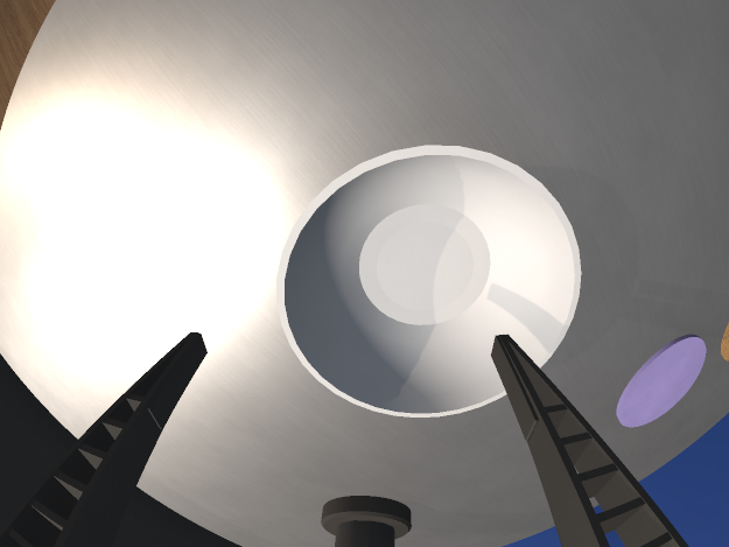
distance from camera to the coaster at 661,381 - 17.8 centimeters
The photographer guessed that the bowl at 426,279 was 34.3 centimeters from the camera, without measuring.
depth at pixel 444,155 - 9.4 centimeters
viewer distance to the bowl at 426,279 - 15.3 centimeters
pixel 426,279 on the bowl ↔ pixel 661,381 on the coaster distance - 22.8 centimeters
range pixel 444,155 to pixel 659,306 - 18.9 centimeters
